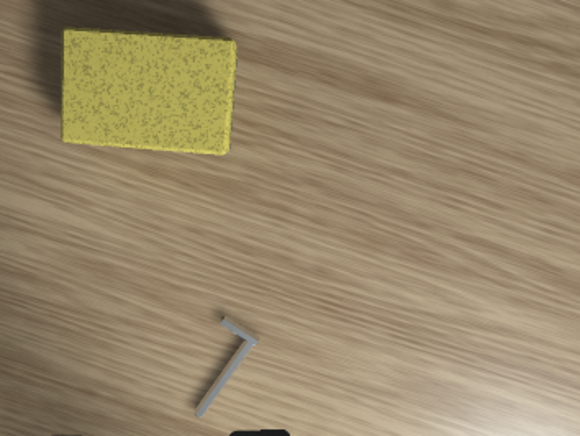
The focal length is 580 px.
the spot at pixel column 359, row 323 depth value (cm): 39
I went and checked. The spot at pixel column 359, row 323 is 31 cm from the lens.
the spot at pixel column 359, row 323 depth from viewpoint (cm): 31
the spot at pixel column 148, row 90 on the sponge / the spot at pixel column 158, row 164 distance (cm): 4
